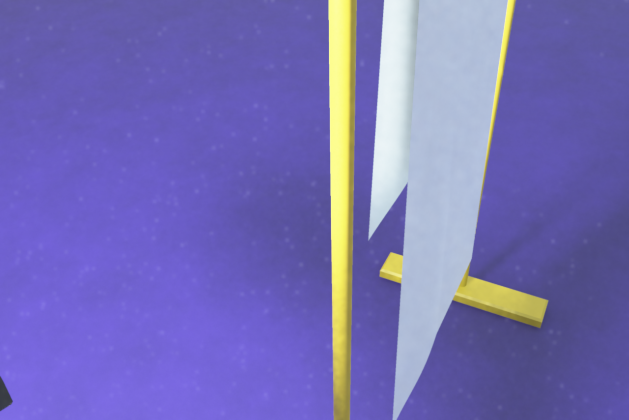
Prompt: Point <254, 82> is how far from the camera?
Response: Around 99.3 cm

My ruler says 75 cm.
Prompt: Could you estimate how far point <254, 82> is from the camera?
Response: 75 cm

